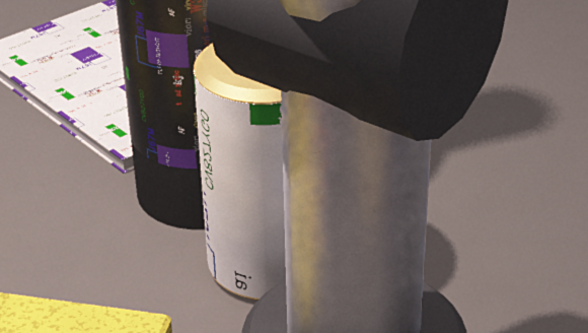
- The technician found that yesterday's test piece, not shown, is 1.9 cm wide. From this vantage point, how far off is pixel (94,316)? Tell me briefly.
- 55.8 cm or so.
